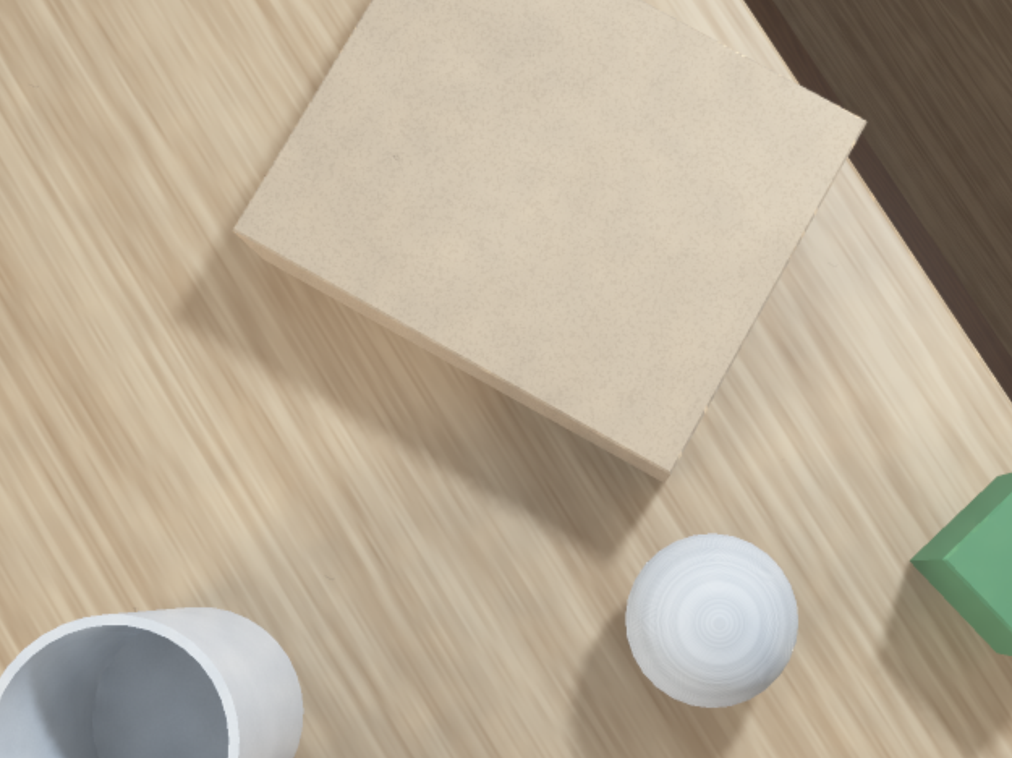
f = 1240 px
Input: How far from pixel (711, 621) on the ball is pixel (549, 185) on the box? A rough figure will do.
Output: A straight line from pixel (549, 185) on the box to pixel (711, 621) on the ball would be 0.15 m long.
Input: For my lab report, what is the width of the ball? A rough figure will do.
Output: The ball measures 0.05 m across.
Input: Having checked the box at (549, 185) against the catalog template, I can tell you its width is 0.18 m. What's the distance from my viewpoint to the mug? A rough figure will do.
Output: Relative to the camera, the mug sits at a depth of 0.47 m.
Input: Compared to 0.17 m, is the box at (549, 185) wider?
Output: yes
